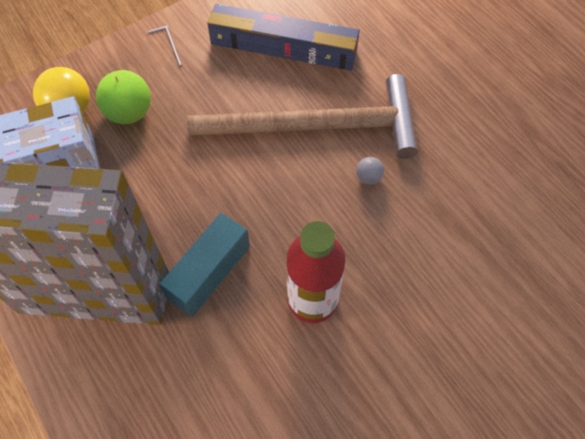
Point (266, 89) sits 32.5 in from the camera.
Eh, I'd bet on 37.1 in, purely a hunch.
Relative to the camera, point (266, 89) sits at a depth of 32.5 in.
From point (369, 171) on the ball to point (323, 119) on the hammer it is 3.7 in.
